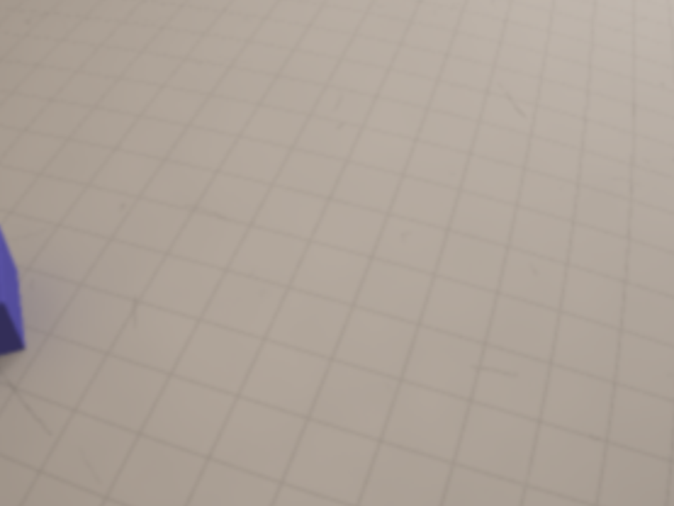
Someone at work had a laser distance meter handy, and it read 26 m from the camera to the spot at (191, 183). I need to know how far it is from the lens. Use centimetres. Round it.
That 26 m doesn't fit this picture. I'd estimate 26cm.
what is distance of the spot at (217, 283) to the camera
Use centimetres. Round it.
23cm
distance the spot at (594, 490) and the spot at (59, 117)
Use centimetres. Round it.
22cm
